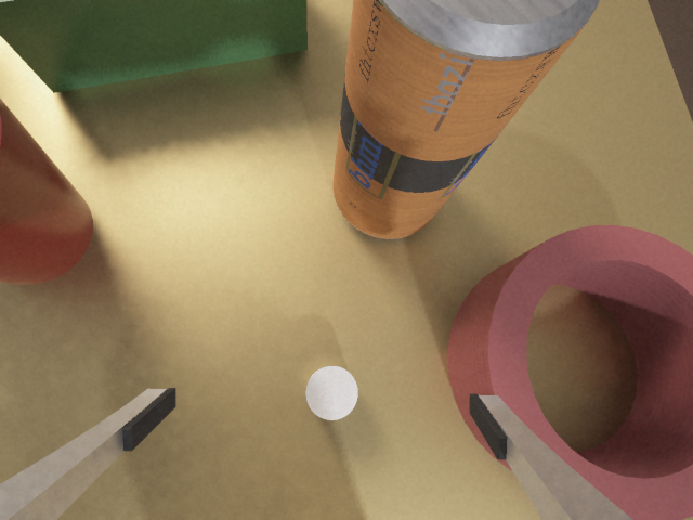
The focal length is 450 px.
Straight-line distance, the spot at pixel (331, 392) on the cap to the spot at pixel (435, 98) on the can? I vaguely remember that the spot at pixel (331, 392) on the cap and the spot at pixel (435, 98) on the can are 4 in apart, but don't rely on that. I'd say 5 in.
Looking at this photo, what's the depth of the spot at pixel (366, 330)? Its depth is about 8 in.
